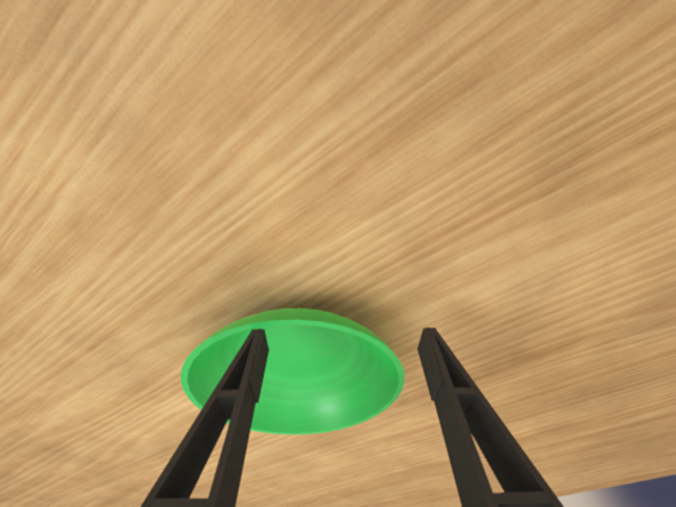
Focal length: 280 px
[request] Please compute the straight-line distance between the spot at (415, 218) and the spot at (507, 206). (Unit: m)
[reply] 0.037 m
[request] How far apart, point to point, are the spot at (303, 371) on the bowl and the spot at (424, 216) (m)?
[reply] 0.12 m
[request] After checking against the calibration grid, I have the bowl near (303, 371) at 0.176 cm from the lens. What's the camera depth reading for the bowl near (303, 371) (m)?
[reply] I think there's been a mix-up: it looks like 0.176 m, not 0.176 cm.
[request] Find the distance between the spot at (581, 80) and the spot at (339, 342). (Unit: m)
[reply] 0.147 m
